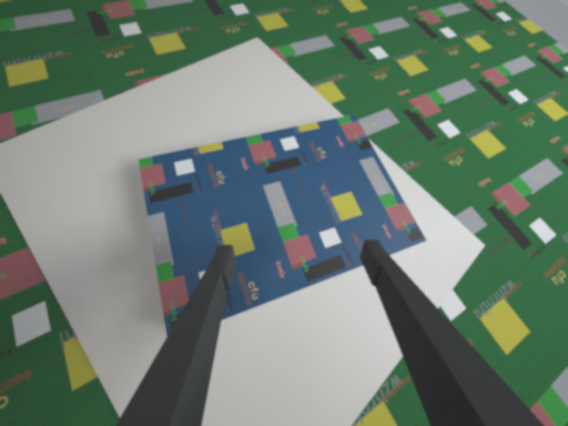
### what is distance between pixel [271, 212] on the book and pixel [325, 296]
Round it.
Approximately 9 cm.

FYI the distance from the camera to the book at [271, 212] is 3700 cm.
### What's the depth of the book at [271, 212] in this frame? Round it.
It looks closer to 19 cm, so I'd double-check that 3700 cm.

